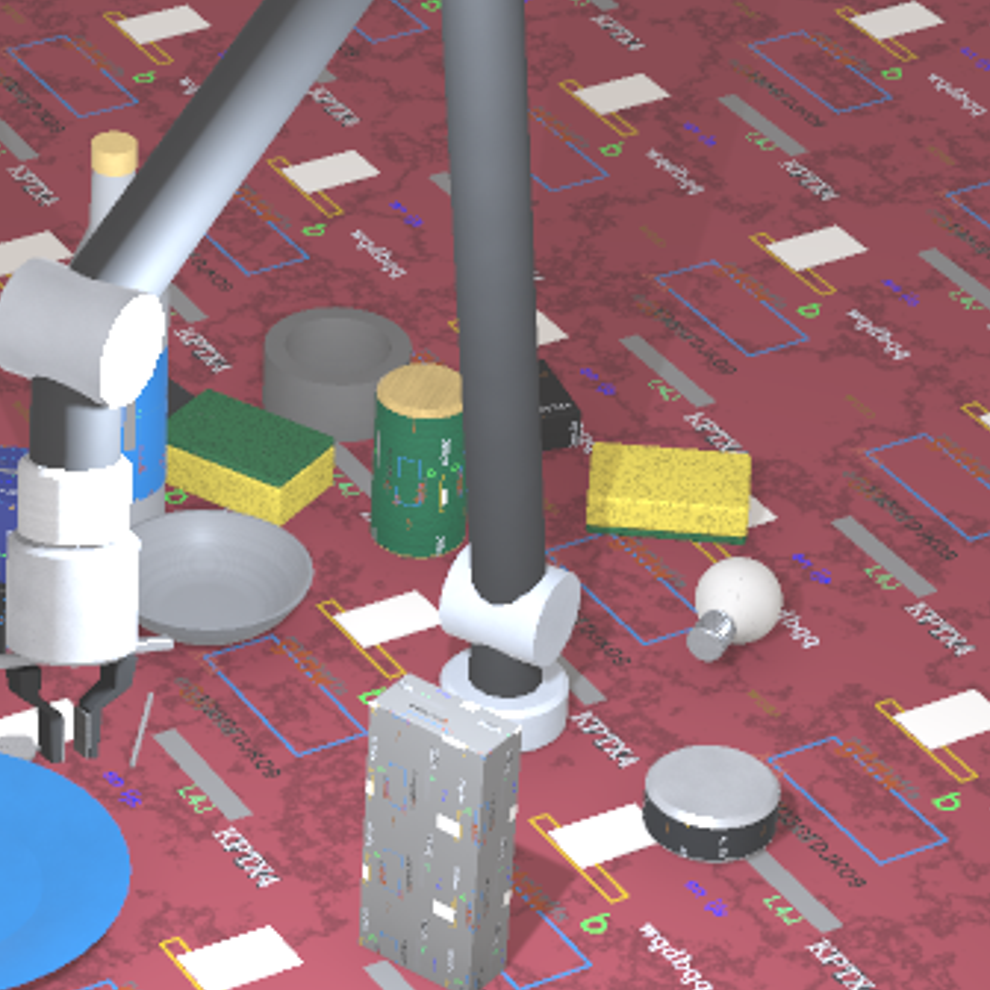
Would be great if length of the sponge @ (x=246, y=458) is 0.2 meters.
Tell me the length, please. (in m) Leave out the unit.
0.1
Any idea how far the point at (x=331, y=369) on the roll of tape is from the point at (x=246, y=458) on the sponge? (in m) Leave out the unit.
0.2
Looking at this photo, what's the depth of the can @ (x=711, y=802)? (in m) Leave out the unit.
3.1
